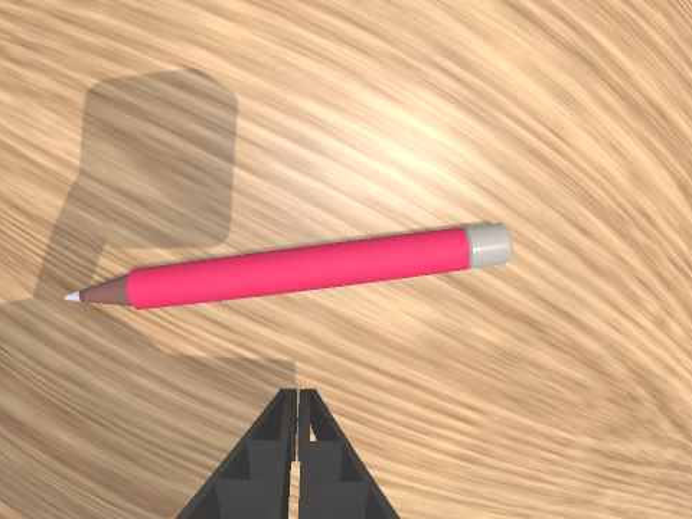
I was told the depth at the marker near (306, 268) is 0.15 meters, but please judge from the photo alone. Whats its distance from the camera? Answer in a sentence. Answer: In camera coordinates, the marker near (306, 268) has a depth of 0.108 meters.
